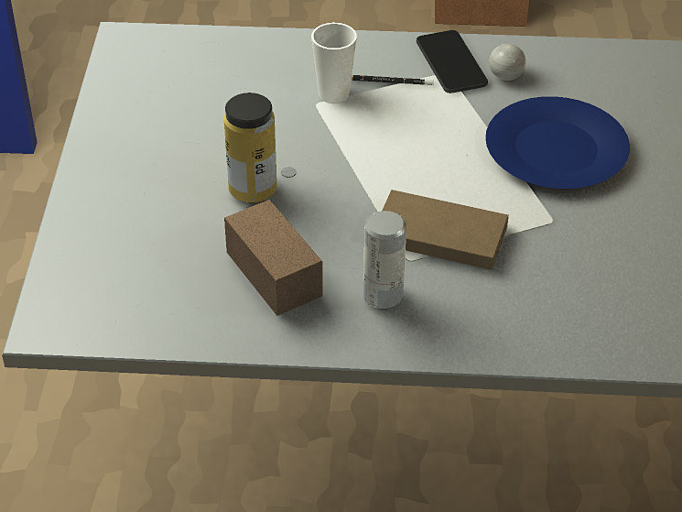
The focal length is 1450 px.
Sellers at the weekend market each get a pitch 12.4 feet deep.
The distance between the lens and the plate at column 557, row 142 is 7 feet.
